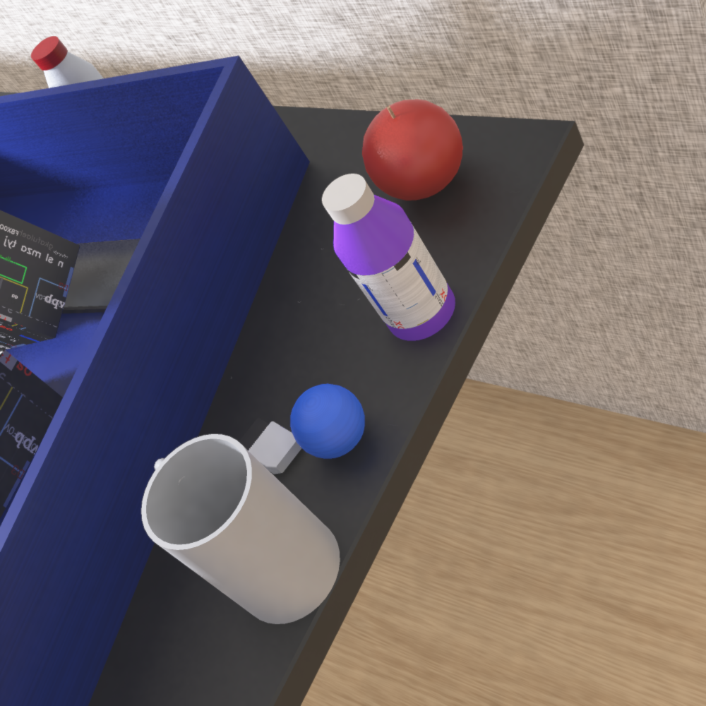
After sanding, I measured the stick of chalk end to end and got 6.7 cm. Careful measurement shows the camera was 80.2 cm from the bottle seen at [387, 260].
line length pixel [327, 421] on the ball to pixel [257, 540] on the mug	13.3 cm
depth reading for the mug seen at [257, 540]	70.1 cm
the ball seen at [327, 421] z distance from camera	80.2 cm
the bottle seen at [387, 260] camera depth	80.2 cm
